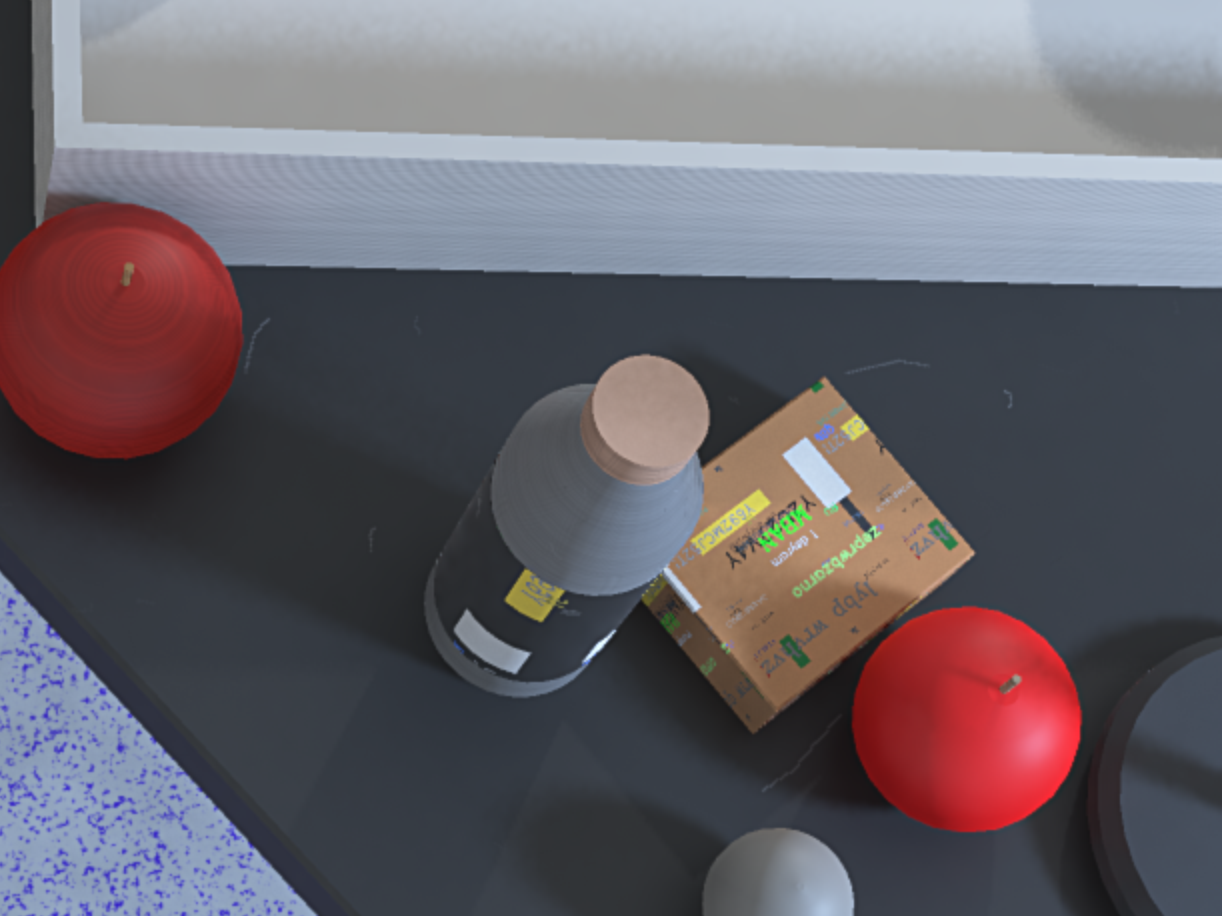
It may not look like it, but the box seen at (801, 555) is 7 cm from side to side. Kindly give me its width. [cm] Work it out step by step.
Actual span: about 7.0 cm, as given
There's nothing to calculate: the width is 7.0 cm.
